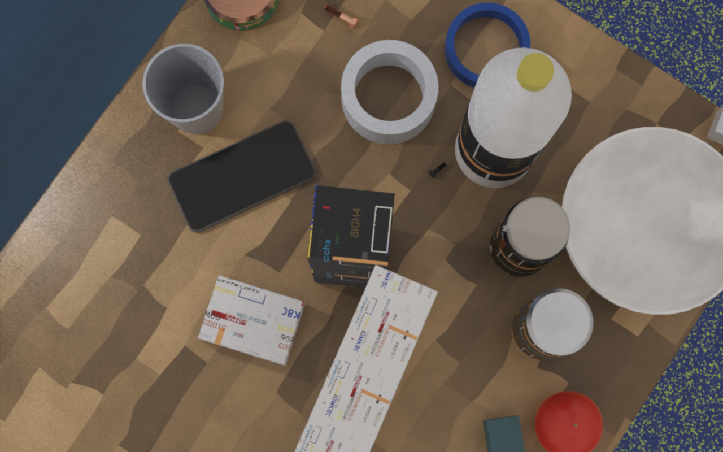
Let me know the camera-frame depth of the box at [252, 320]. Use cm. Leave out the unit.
127.9
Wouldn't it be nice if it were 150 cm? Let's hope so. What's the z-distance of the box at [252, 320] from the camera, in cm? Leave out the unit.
127.9
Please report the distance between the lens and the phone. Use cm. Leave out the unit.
132.3
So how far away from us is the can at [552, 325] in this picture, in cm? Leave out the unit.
118.6
